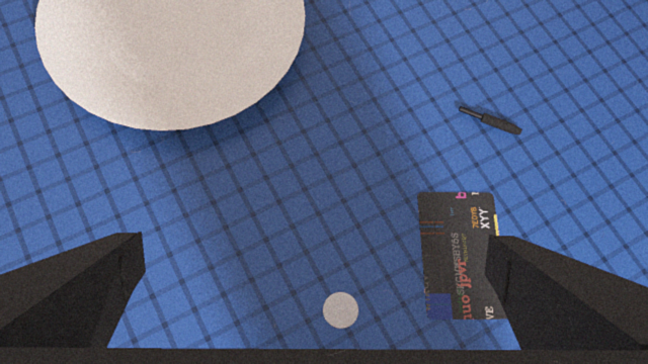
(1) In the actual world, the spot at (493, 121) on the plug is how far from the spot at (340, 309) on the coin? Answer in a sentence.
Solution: Going straight from the spot at (493, 121) on the plug to the spot at (340, 309) on the coin covers 7 inches.
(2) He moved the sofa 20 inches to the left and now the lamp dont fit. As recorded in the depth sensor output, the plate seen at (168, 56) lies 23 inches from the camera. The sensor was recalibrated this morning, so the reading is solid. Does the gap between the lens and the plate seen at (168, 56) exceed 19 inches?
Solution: yes
